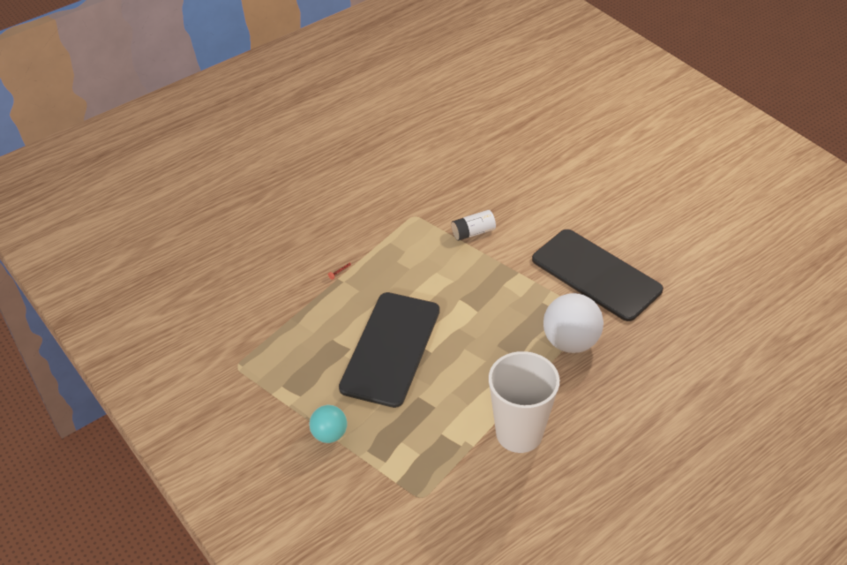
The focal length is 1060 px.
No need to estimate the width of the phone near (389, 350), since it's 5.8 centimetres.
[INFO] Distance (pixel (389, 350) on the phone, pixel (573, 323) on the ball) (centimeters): 16.1
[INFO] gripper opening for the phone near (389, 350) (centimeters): 5.8
